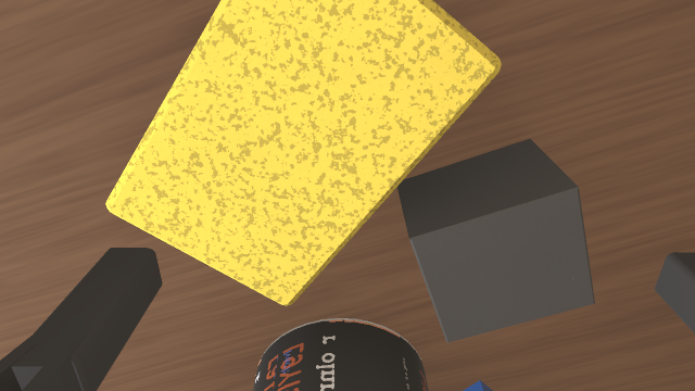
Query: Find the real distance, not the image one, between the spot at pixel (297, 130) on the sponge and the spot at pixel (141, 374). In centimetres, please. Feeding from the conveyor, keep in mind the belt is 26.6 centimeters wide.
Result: 13.3
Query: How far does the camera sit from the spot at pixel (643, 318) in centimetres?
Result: 17.2
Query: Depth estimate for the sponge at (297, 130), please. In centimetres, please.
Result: 11
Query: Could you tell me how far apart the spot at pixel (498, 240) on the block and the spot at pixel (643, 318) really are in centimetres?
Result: 9.9
